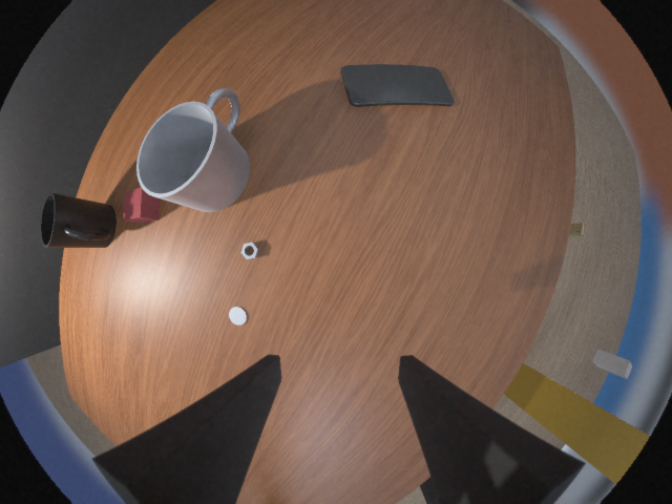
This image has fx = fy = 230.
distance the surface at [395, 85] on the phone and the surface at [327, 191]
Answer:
0.164 meters
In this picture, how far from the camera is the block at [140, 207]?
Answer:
0.184 meters
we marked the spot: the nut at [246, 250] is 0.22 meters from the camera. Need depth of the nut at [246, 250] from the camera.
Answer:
0.22 meters
